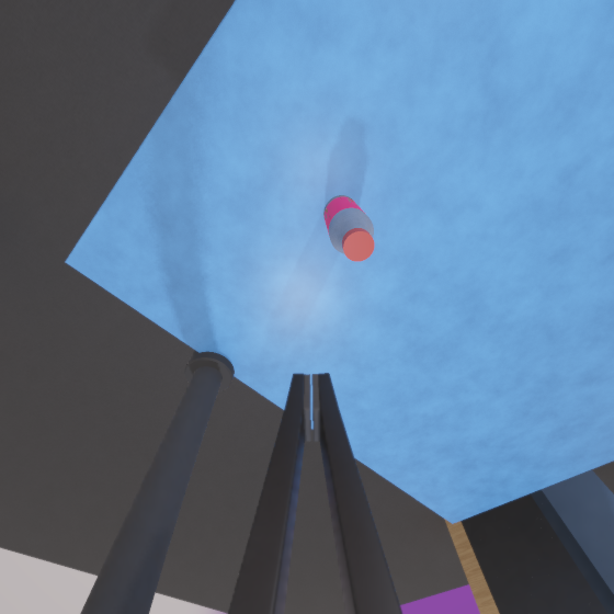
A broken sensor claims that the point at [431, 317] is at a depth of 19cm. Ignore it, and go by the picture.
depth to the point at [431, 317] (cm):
49.8
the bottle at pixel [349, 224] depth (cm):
28.9
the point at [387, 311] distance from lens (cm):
49.1
